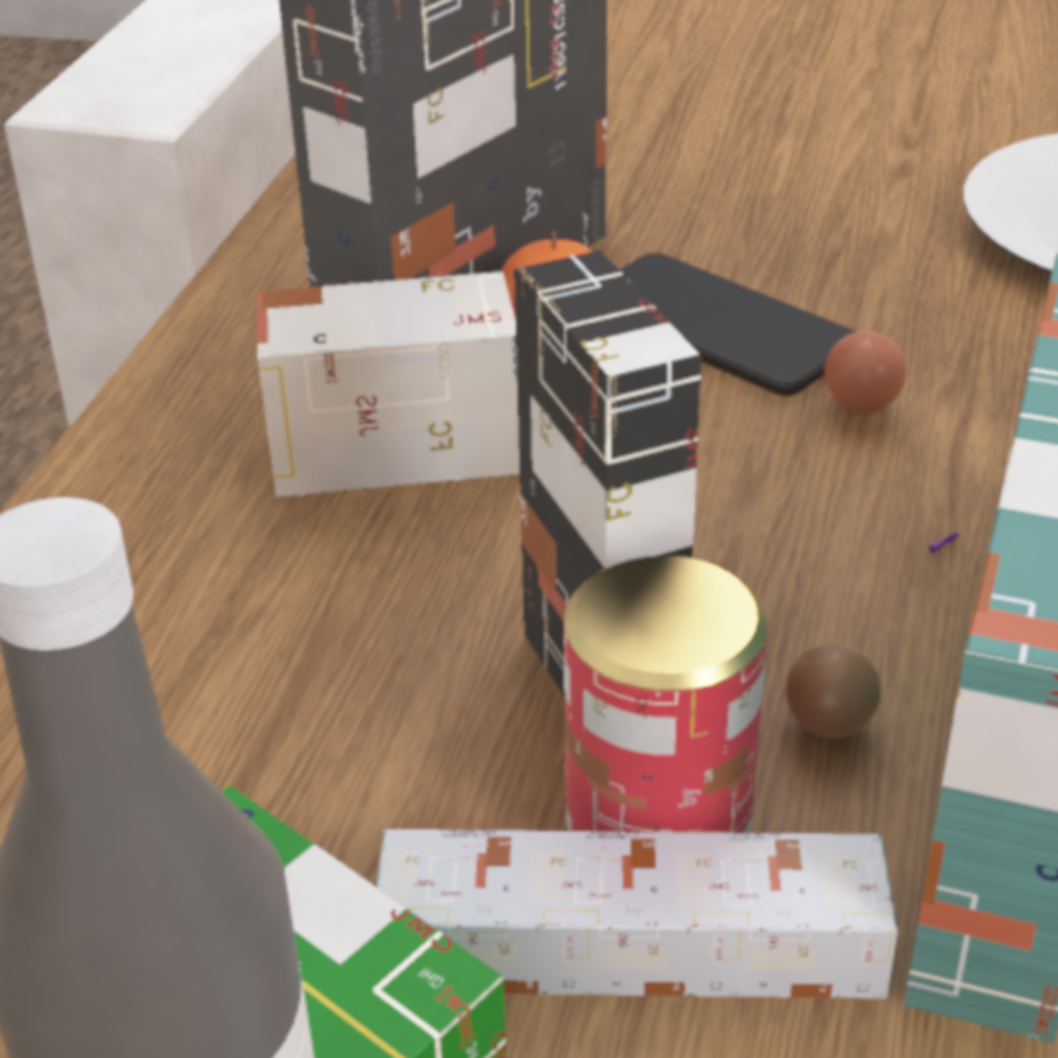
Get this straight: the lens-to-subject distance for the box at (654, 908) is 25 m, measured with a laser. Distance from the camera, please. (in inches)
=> I think there's been a mix-up: it looks like 24.7 inches, not 25 m.
